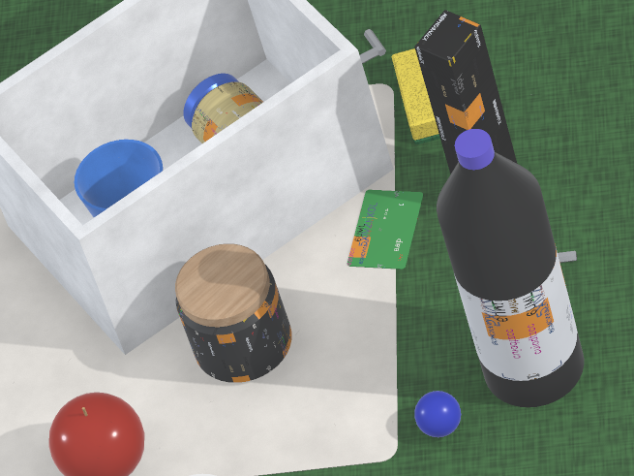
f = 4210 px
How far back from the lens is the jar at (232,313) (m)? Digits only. 3.63
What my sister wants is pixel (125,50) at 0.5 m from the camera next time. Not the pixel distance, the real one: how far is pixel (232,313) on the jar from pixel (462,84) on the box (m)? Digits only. 0.28
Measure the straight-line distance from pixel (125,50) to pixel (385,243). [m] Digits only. 0.29
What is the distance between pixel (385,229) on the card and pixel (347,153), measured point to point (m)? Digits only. 0.08
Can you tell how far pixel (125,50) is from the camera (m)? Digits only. 3.8
